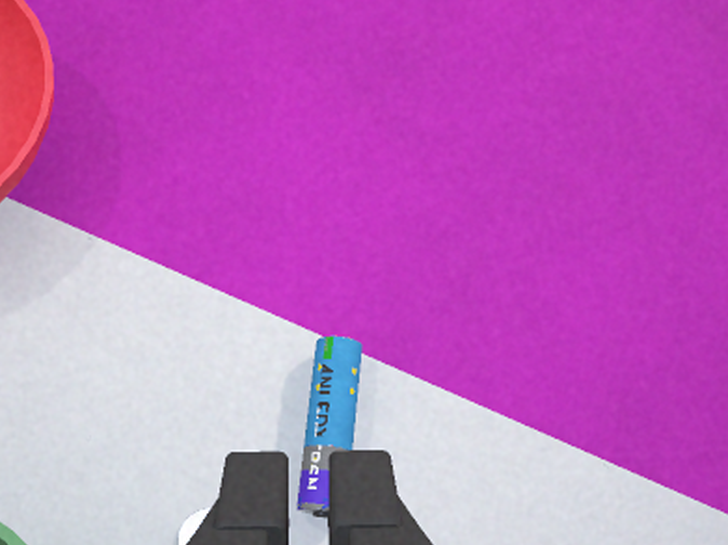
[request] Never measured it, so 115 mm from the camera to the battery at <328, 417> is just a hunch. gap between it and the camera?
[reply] 295 mm.
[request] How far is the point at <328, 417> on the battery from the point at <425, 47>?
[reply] 193 mm.
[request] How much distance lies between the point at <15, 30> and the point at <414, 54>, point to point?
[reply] 179 mm.
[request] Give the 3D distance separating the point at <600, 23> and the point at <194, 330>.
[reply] 253 mm.
